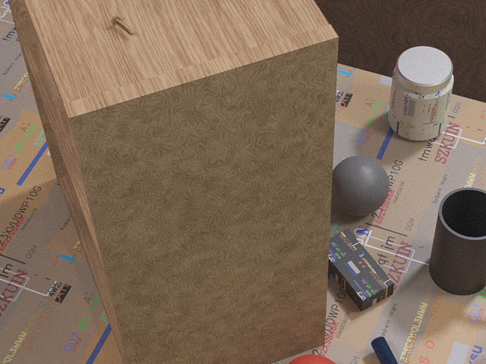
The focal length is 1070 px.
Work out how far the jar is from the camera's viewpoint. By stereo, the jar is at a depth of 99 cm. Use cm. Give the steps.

Depth: about 99.0 cm (your figure)
So the depth is 99.0 cm.
